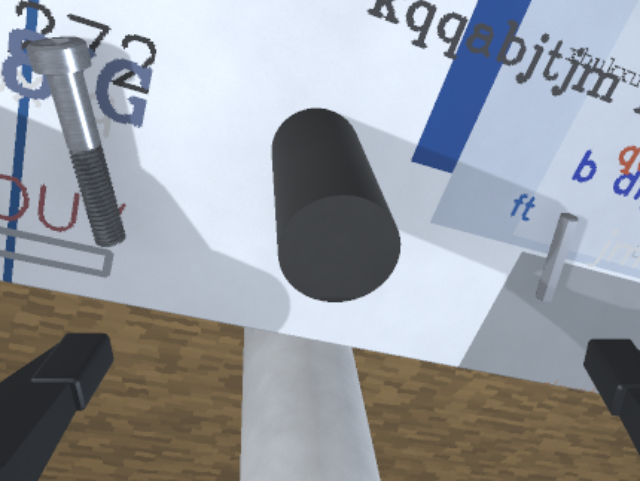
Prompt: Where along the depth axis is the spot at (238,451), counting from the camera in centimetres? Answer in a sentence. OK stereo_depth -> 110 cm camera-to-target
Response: Along the camera's viewing axis, the spot at (238,451) is 110 cm out.

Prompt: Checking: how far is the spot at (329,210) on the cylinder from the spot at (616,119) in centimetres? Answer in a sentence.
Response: The spot at (329,210) on the cylinder and the spot at (616,119) are 12 cm apart.

